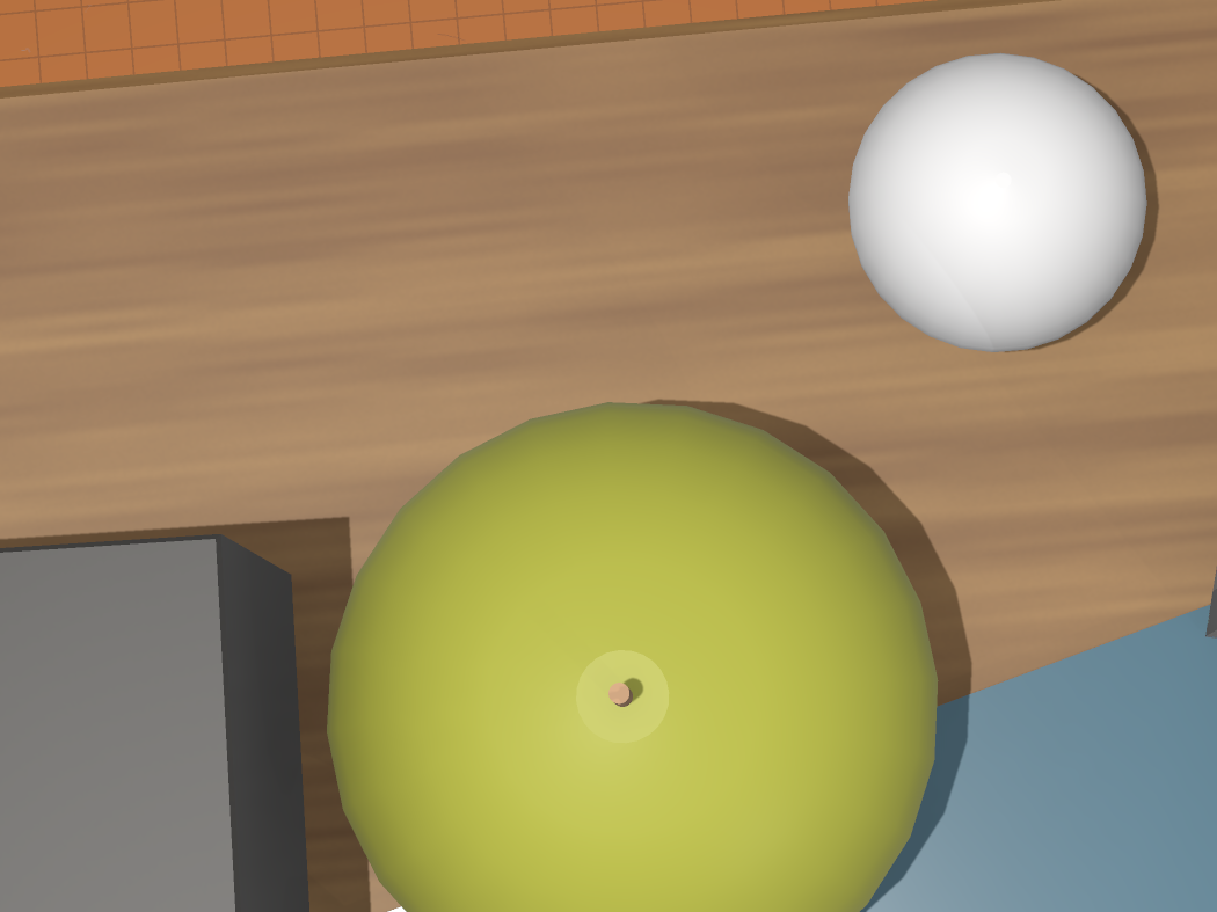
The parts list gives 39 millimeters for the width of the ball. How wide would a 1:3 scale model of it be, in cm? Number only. 1.3
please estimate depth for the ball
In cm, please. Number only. 58.7
